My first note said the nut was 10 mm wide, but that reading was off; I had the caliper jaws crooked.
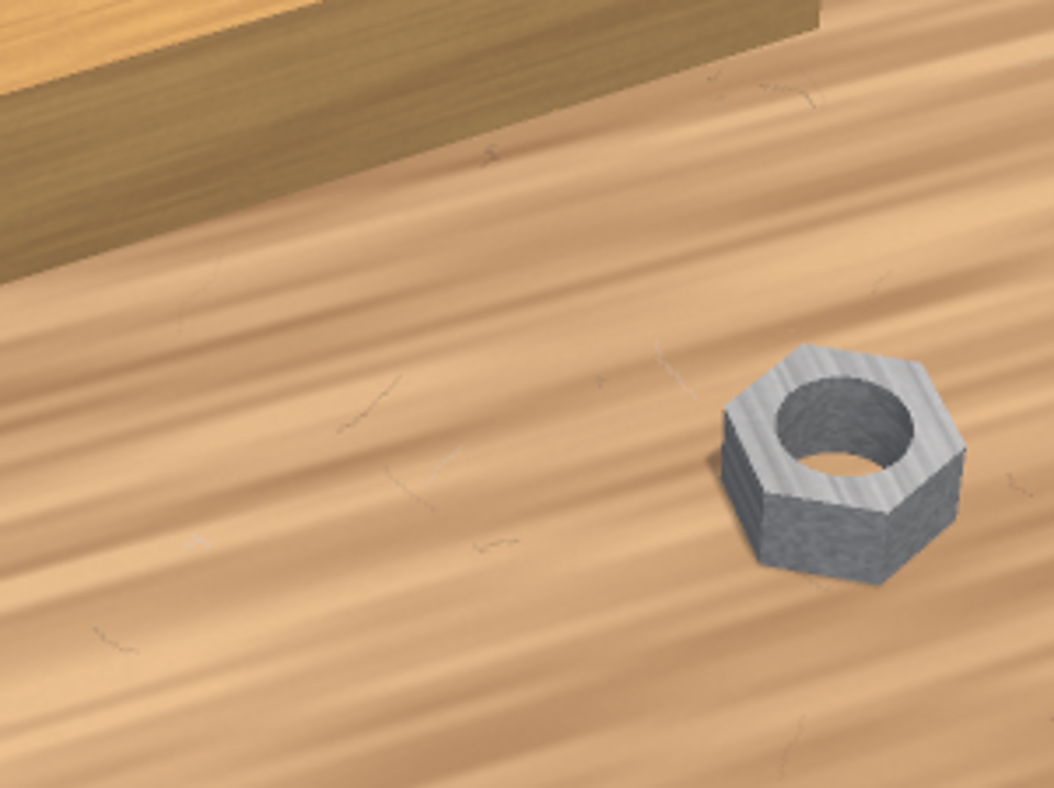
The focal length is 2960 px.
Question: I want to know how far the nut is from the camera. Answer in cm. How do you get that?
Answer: True size: about 1.8 cm
Opposite edges: (723, 445), (958, 483)
Apparent size = sqrt((958 - 723)^2 + (483 - 445)^2) = 238 px
Depth = focal length * true size / apparent size = 2960 * 1.8 / 238 = 22.4 cm
